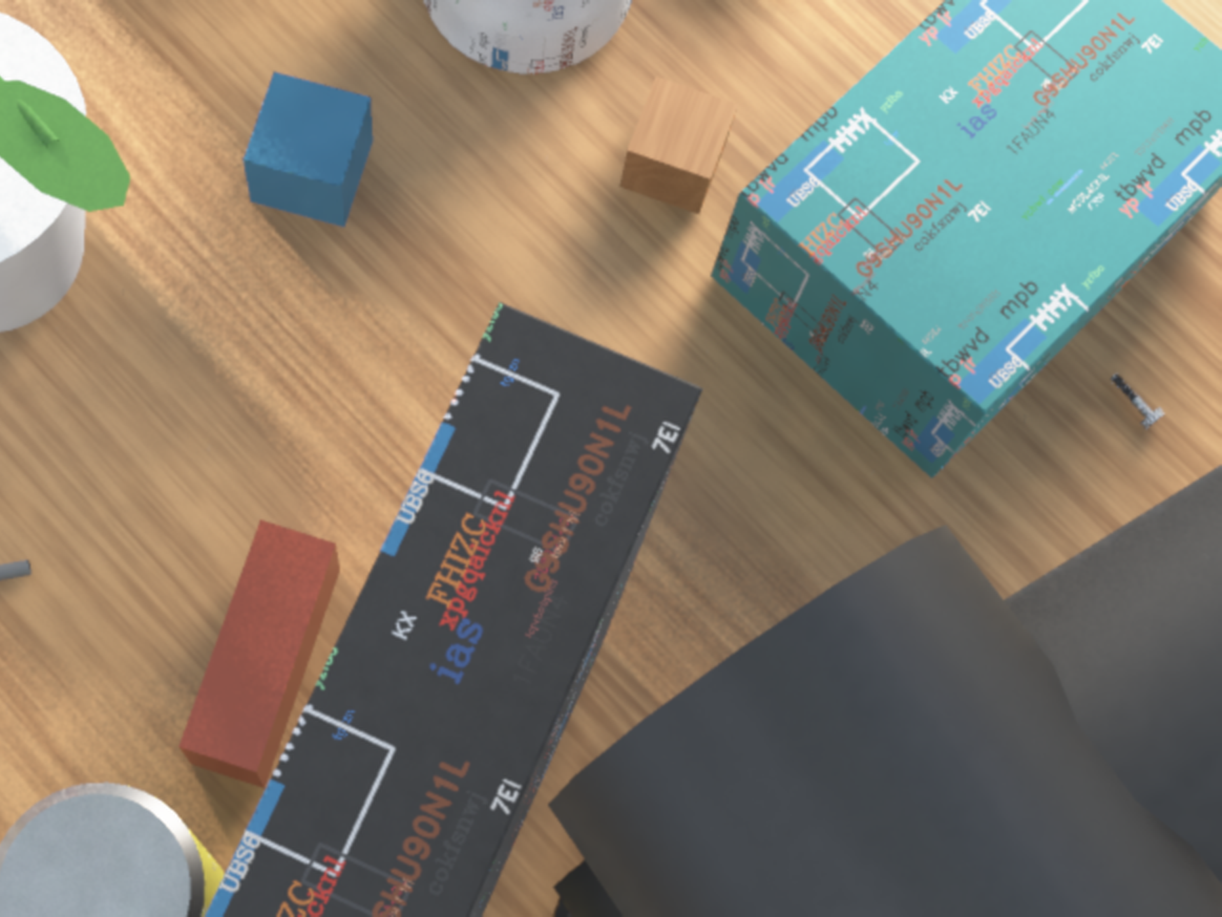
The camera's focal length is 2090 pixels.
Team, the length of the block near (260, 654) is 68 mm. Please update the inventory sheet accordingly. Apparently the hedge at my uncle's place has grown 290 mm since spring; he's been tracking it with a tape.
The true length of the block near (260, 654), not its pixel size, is 68 mm.
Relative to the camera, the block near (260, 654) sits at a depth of 563 mm.
